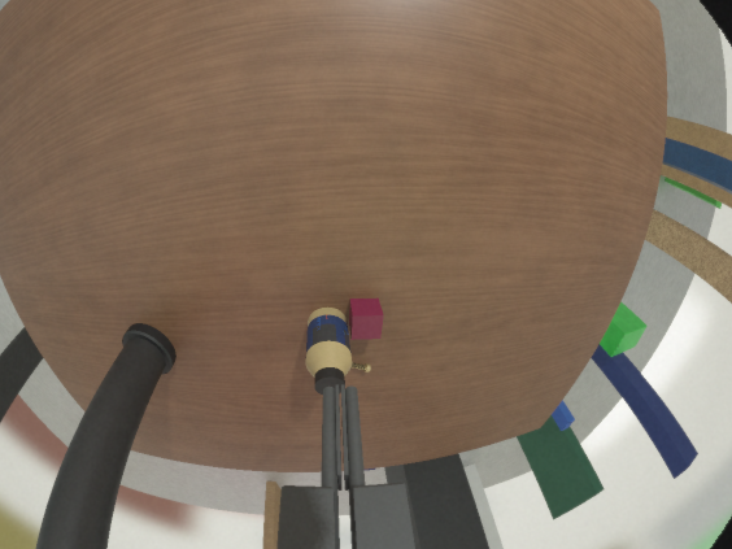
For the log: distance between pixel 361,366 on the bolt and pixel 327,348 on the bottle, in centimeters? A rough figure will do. 12 cm
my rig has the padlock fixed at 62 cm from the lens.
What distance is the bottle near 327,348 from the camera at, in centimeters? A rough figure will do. 27 cm
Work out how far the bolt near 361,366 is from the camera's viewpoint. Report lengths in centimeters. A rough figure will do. 37 cm
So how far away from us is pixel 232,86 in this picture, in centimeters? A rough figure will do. 20 cm
